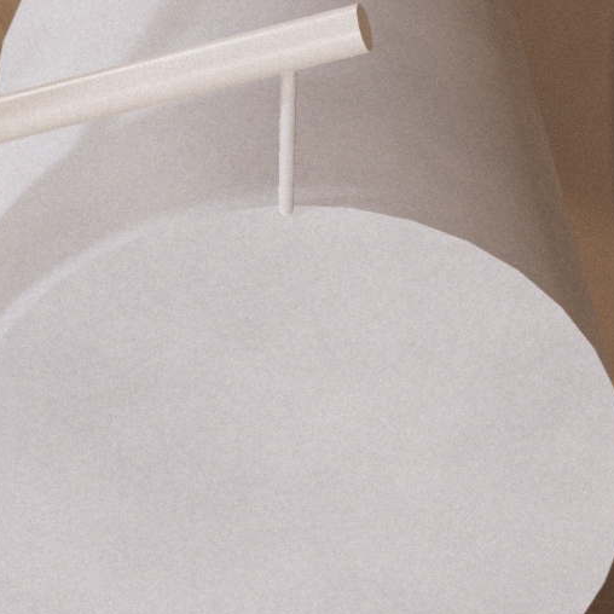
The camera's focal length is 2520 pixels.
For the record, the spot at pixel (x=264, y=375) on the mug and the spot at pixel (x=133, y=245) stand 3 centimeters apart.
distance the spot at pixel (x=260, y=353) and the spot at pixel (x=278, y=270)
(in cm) about 1.5 centimeters
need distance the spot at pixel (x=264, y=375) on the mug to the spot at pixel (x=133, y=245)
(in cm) 3 centimeters
